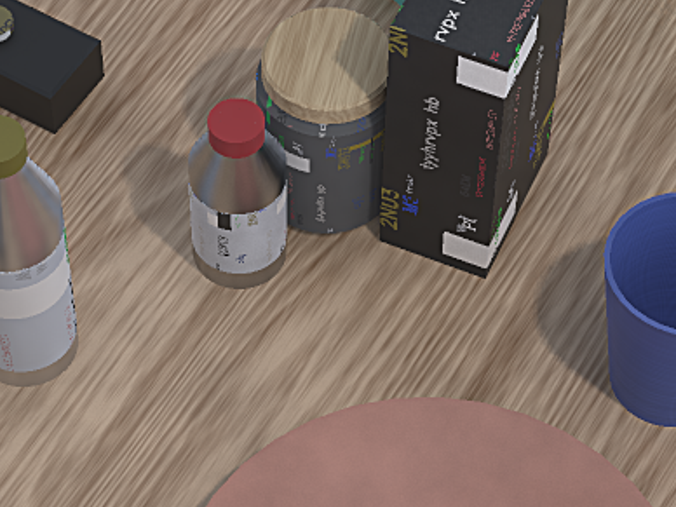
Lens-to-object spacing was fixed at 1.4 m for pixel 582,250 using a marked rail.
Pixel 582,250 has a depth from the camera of 1.4 m.
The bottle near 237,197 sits 1.3 m from the camera.
